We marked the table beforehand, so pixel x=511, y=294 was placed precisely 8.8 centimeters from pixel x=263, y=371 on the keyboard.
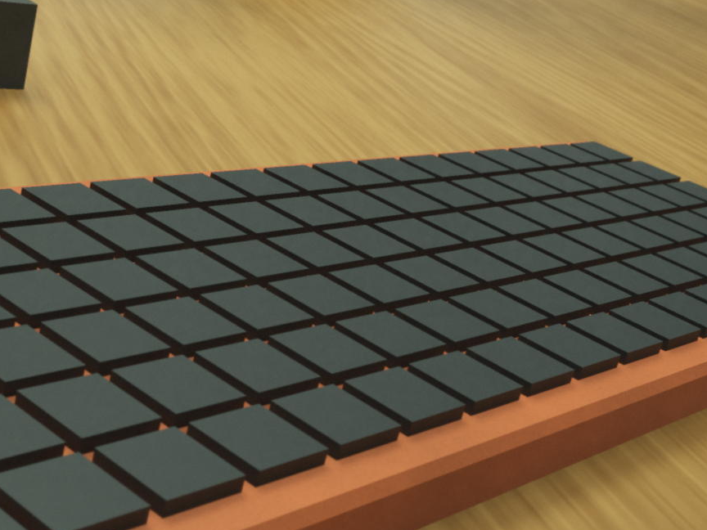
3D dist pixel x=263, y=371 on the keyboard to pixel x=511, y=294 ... 8.8 centimeters
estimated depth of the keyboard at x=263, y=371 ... 24.1 centimeters
